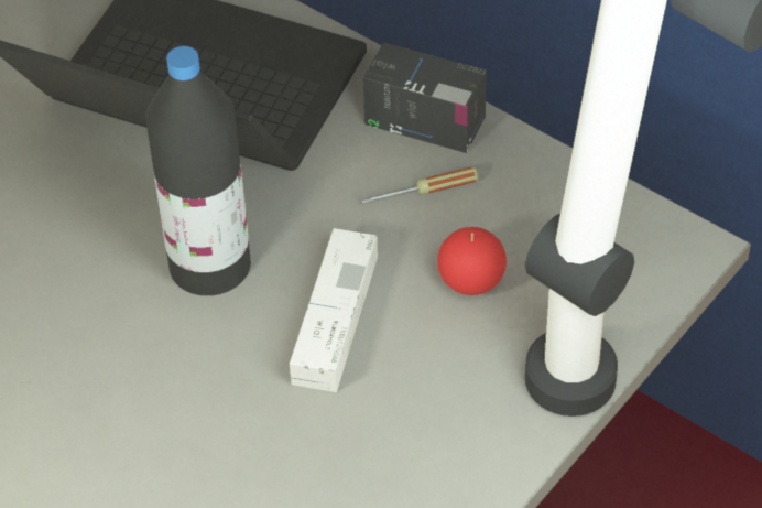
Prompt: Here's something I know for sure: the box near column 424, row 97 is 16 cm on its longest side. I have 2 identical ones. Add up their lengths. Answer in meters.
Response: 0.32 m

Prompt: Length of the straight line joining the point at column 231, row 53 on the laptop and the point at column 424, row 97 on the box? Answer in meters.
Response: 0.3 m

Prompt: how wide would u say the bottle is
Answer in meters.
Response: 0.1 m

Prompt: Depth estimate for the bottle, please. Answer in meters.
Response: 2.36 m

